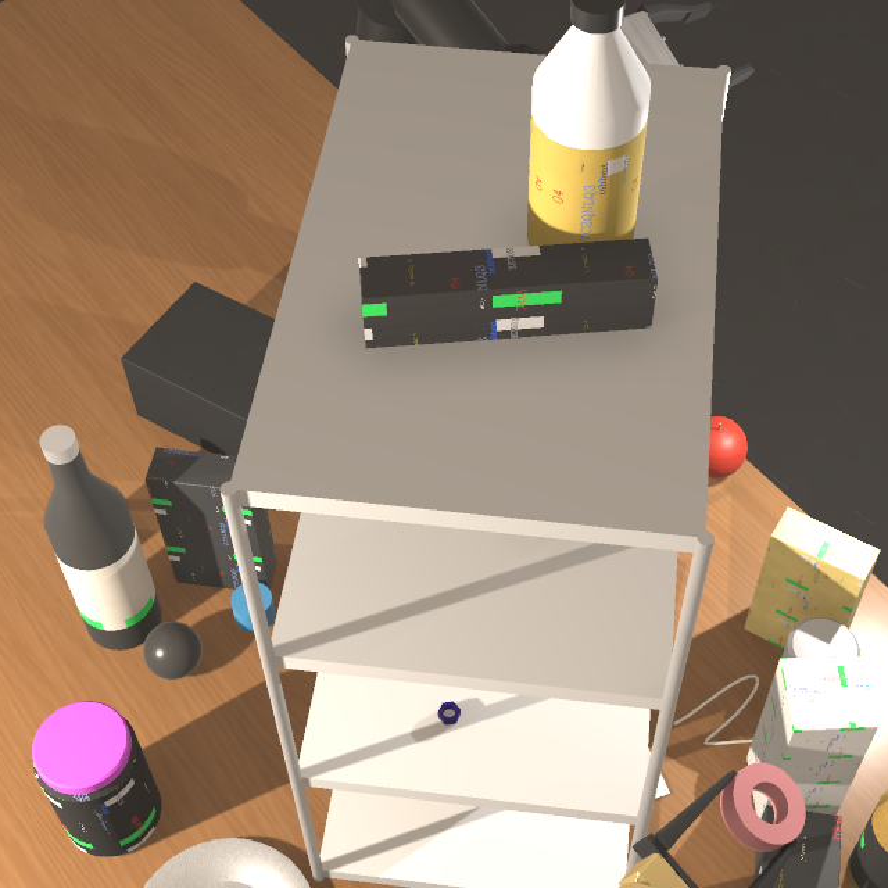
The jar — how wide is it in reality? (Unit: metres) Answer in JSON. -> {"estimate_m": 0.084}
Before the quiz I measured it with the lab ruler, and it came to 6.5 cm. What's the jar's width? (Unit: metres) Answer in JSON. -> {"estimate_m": 0.065}
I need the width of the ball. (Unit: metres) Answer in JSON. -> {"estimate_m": 0.041}
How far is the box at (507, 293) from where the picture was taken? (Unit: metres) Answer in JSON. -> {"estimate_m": 0.693}
